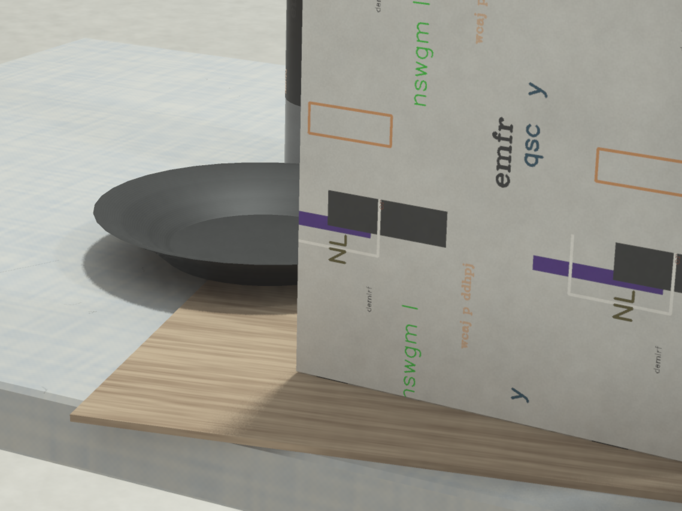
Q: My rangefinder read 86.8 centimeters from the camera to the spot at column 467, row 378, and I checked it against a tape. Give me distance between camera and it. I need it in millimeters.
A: 868
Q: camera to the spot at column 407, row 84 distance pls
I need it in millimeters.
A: 842
